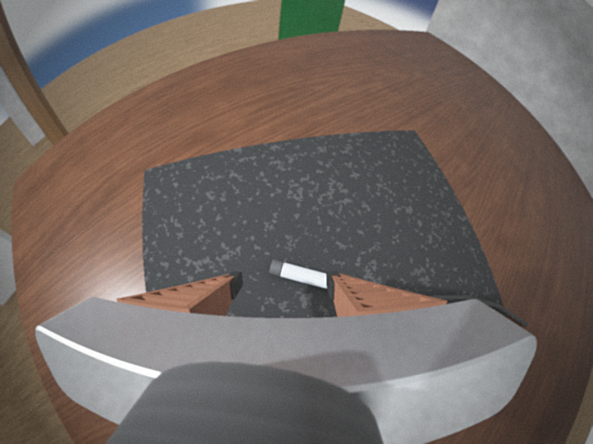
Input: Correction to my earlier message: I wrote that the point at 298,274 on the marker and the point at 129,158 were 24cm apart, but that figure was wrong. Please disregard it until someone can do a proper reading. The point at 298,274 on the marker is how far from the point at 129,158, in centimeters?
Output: 26.5
